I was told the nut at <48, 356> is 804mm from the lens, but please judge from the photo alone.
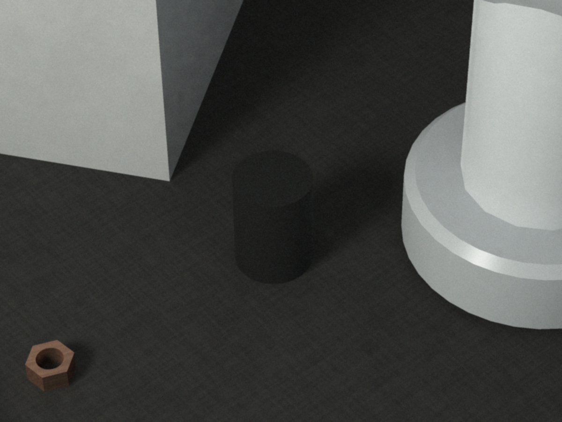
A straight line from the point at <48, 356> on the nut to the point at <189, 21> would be 152mm long.
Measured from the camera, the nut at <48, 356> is 676mm away.
